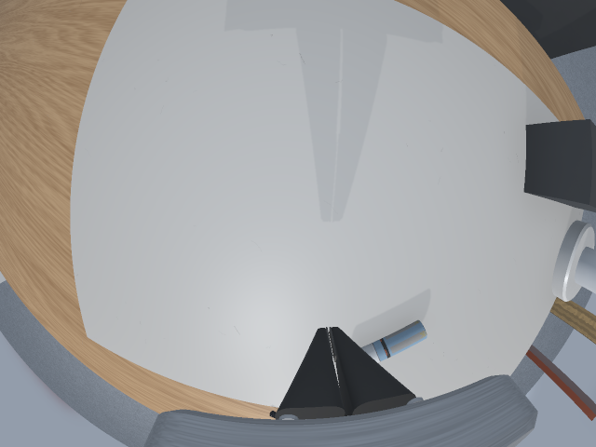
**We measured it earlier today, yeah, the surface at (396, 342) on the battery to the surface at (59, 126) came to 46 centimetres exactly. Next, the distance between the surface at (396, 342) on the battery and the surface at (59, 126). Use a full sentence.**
The 3D distance between the surface at (396, 342) on the battery and the surface at (59, 126) comes to 46 centimetres.

